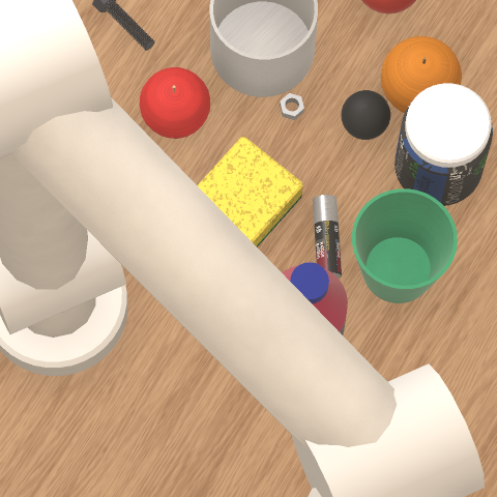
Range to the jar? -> 2.09 metres
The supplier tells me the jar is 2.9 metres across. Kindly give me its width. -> Roughly 0.07 metres. The 2.9 metres figure must have the wrong number or unit.
